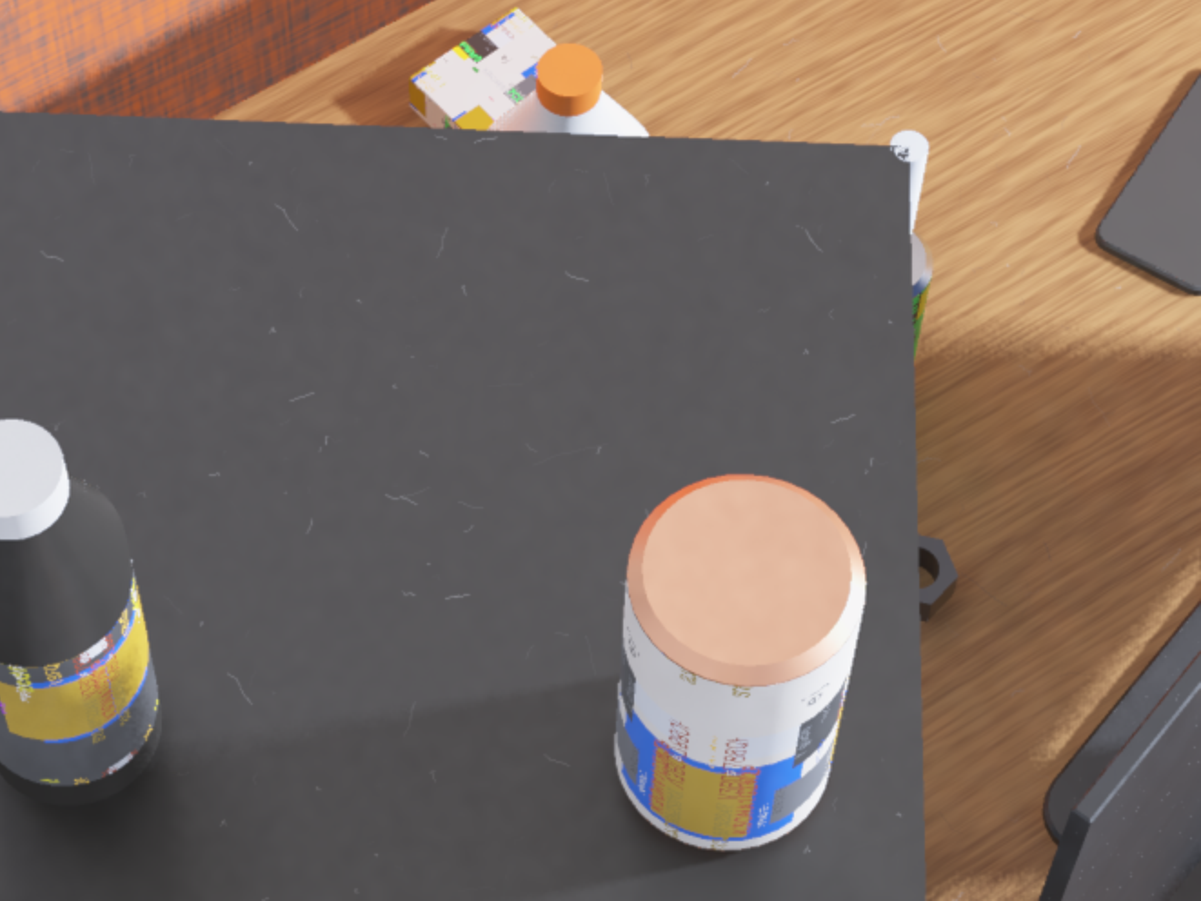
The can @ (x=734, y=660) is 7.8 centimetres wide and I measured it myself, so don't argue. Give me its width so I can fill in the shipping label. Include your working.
Physical span ≈ 7.8 cm, as given
Answer: 7.8 cm
